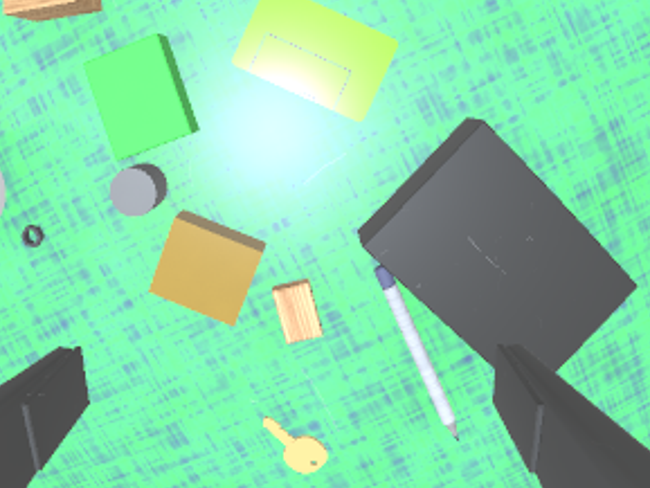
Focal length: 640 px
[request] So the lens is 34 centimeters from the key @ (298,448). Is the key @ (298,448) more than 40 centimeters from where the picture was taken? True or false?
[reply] False.
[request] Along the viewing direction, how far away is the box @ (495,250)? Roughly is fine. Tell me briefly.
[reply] The depth is 28 centimeters.
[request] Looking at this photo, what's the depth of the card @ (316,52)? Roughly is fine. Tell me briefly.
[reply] The depth is 29 centimeters.
